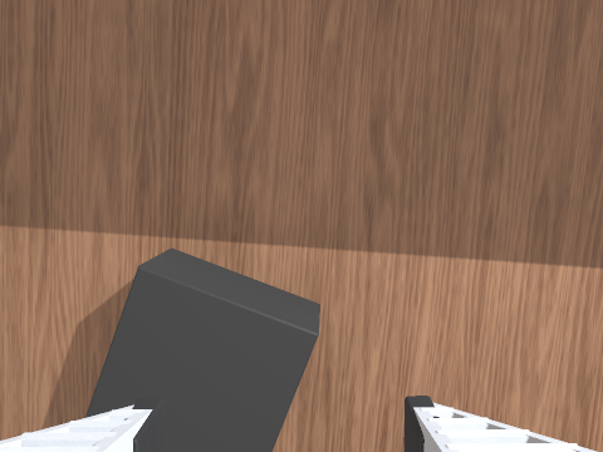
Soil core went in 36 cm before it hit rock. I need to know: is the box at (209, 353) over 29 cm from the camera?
No.
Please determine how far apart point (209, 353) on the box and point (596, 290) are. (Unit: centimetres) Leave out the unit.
19
